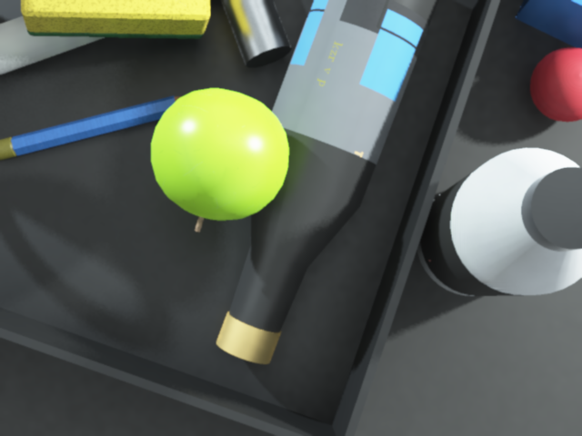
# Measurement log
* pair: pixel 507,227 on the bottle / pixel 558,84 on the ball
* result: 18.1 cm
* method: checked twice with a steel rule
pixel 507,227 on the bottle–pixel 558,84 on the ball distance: 18.1 cm
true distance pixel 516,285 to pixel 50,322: 31.6 cm
